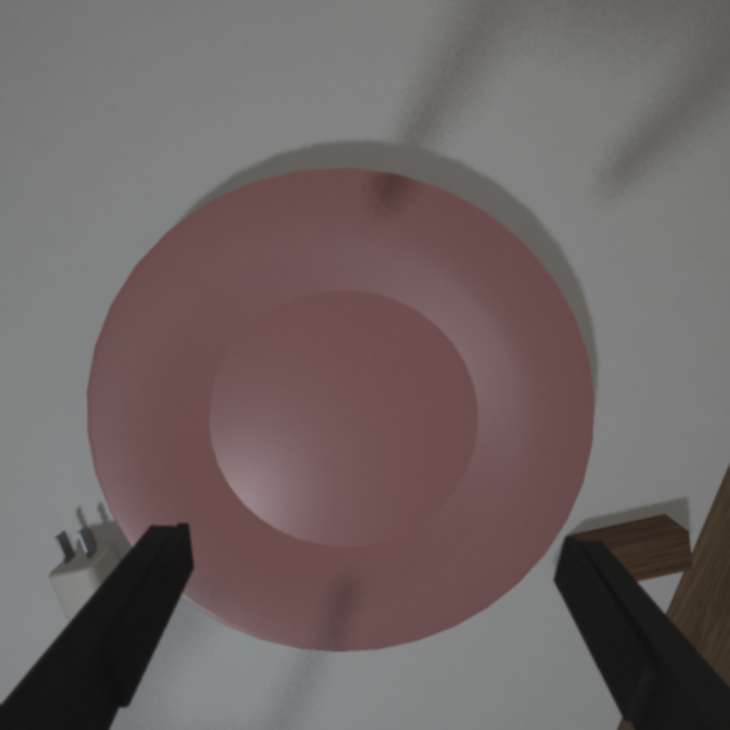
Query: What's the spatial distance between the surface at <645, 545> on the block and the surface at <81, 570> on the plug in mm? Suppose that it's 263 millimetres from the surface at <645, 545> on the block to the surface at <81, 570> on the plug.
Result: 263 millimetres
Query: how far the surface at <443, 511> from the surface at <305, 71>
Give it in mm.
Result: 206 millimetres
